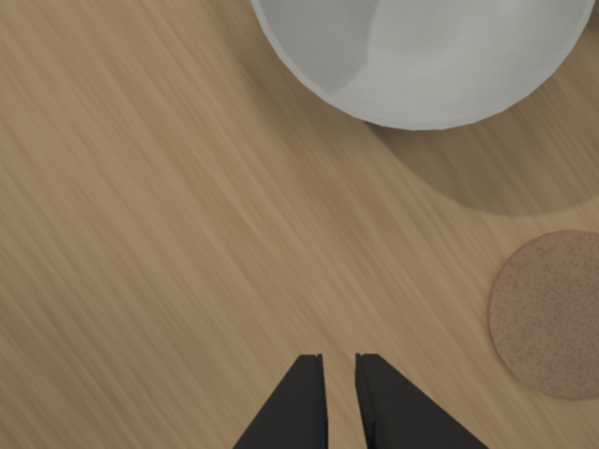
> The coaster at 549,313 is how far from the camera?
25 cm
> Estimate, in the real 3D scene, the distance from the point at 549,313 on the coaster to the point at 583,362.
3.1 cm
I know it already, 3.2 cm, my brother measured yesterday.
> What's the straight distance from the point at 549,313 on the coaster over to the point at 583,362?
3.2 cm
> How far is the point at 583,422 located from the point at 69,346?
28 cm
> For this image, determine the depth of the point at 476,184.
26.2 cm
